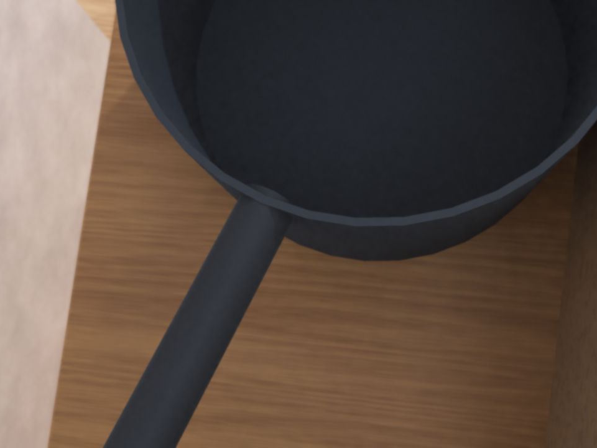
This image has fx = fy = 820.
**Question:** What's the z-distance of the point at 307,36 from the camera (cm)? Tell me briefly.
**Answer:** Its depth is about 42.4 centimetres.

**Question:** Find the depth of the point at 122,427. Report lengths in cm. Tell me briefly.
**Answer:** Approximately 27.3 centimetres.

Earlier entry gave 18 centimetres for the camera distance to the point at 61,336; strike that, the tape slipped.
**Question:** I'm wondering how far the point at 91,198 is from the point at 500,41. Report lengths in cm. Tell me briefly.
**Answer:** Around 22.2 centimetres.

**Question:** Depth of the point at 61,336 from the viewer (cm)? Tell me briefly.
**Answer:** 88.4 centimetres.

